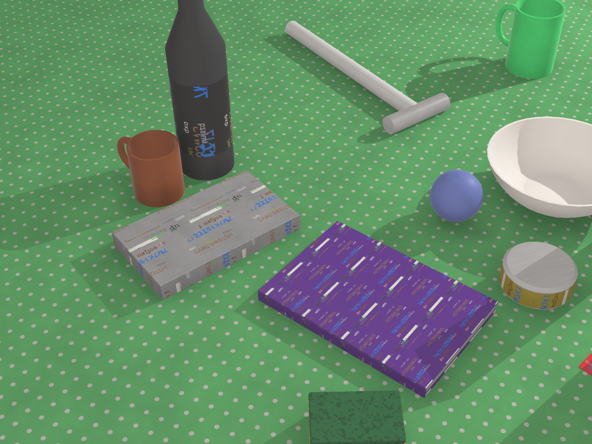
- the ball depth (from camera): 1.02 m
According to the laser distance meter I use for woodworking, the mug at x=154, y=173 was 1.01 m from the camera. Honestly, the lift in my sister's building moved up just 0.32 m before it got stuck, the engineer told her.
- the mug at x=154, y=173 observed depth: 1.01 m
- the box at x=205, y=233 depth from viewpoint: 0.97 m
